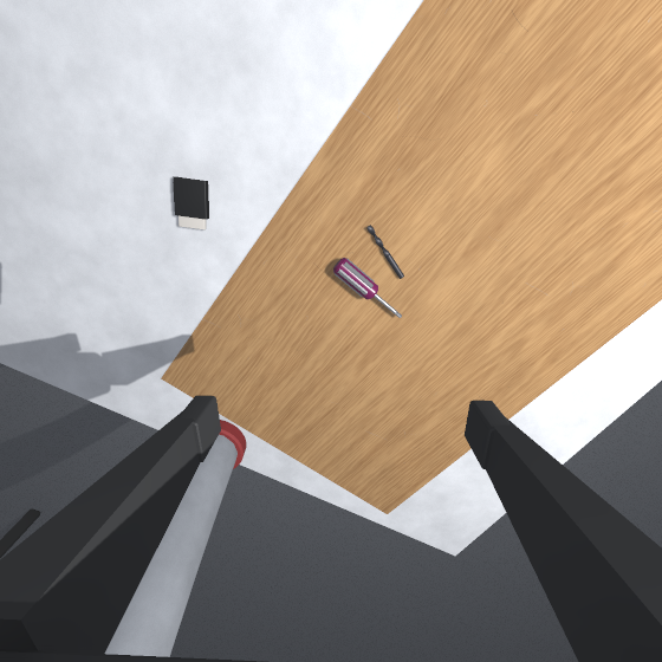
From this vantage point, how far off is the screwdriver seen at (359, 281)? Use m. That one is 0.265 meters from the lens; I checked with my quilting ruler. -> 0.265 meters.
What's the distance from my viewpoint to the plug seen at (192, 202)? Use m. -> About 0.251 meters.
